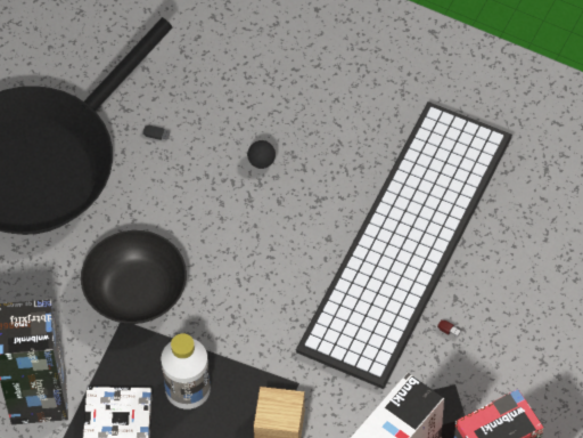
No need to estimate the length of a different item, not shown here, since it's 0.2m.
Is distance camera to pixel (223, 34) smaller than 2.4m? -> no
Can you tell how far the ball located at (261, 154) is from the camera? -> 3.5m
